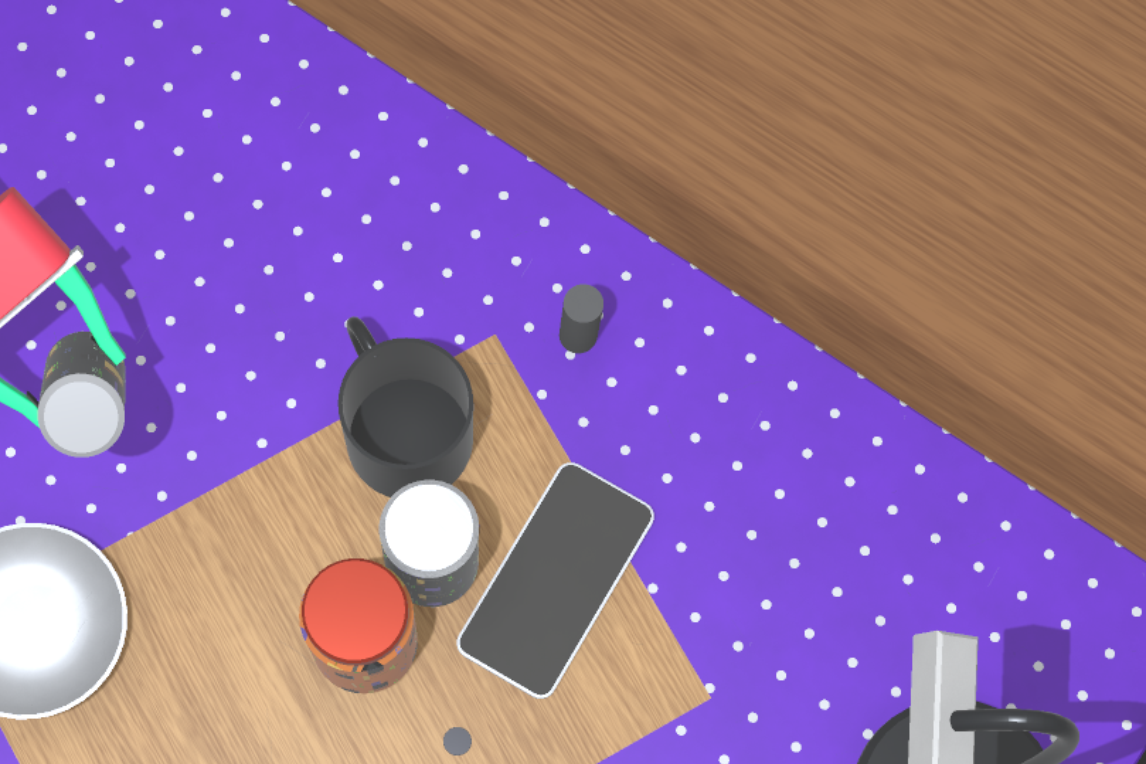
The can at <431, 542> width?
Around 6 cm, I'd say.
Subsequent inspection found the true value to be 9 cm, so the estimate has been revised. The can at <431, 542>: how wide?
I'll go with the given 9 cm.
